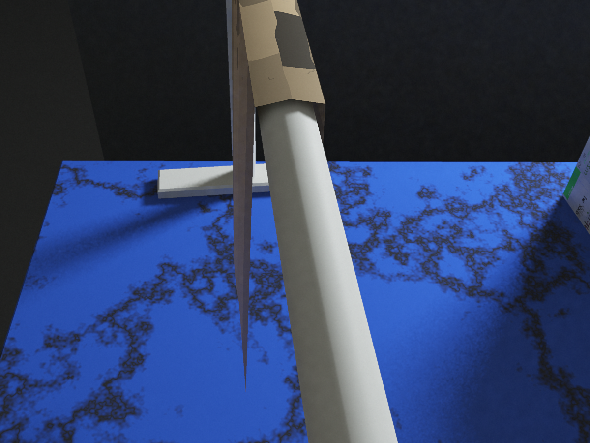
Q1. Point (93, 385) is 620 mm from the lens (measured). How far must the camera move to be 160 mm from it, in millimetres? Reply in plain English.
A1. That comes to 460 mm.

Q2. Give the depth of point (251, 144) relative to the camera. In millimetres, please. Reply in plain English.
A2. Relative to the camera, point (251, 144) sits at a depth of 327 mm.

